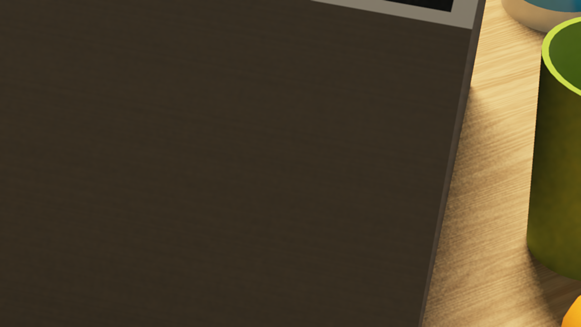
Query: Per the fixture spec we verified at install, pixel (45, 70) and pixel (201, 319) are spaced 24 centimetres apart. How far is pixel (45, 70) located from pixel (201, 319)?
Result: 24 centimetres.
